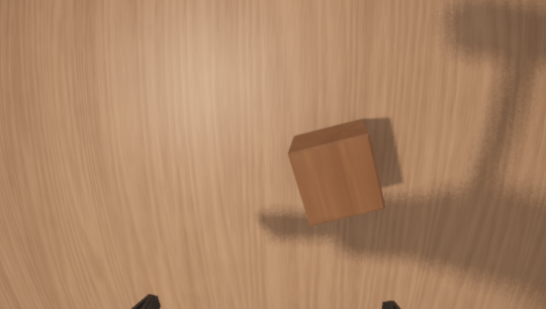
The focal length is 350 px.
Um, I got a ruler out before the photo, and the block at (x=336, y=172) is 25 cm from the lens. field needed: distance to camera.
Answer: It's 25 cm, as stated.
